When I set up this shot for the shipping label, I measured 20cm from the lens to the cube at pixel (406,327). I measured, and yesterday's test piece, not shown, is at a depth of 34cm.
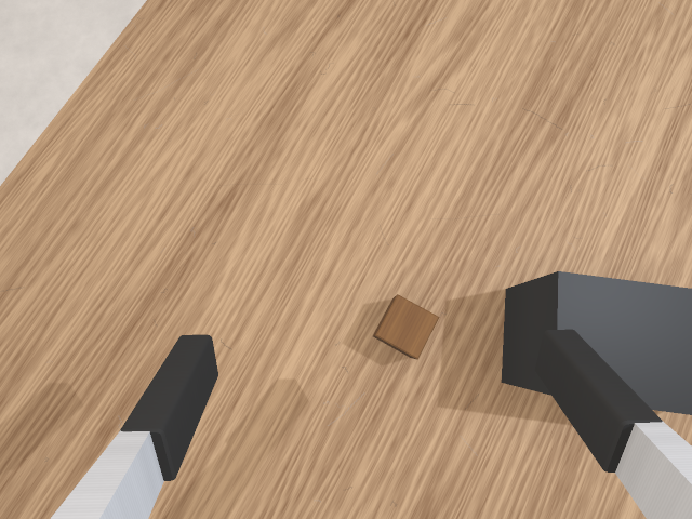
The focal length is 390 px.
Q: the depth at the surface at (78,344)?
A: 22.2cm
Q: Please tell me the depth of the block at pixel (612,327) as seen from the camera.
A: 16.8cm
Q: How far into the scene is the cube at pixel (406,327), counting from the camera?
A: 20cm
